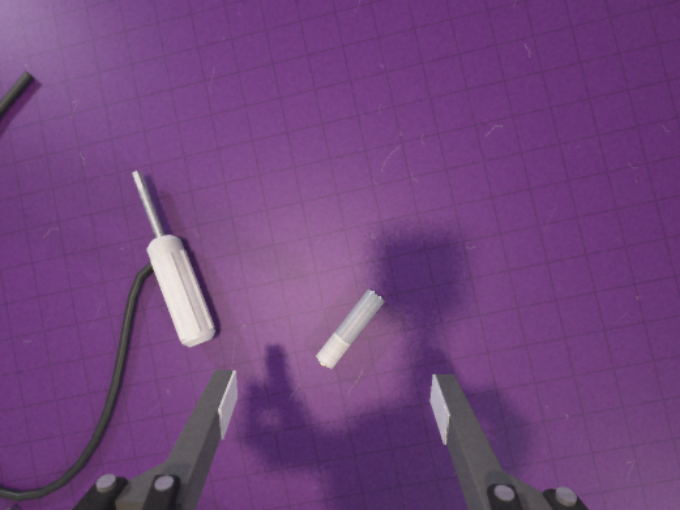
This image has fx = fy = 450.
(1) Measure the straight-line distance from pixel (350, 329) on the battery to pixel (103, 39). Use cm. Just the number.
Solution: 21
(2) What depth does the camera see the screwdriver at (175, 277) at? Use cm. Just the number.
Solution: 22
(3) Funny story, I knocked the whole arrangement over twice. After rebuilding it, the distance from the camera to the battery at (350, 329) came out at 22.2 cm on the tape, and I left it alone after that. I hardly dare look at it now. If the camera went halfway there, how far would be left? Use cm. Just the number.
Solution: 11.1
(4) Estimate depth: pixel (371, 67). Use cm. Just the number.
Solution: 24.3
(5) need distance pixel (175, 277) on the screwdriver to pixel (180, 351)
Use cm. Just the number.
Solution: 4.4
